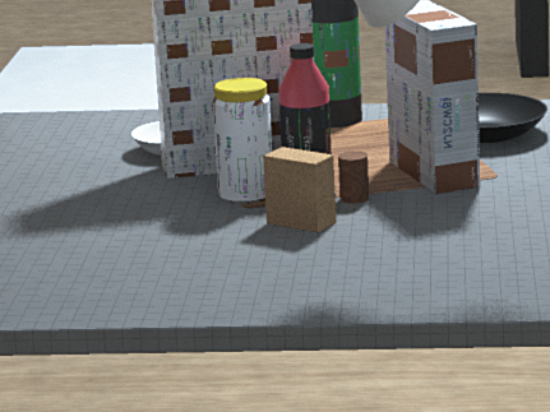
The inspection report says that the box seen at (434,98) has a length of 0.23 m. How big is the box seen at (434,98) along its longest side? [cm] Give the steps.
Physical size ~ 23.0 cm, as given
So the length is 23.0 cm.
